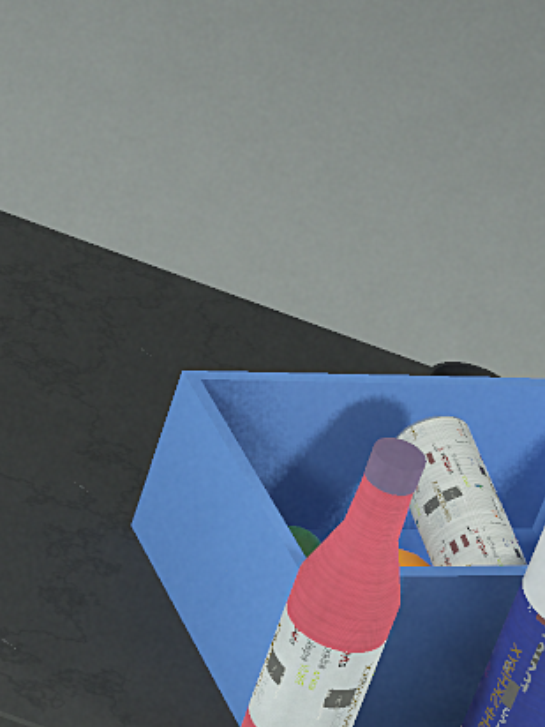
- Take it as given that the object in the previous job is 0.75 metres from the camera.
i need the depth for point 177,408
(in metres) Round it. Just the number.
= 2
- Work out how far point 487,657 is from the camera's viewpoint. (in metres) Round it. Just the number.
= 1.9
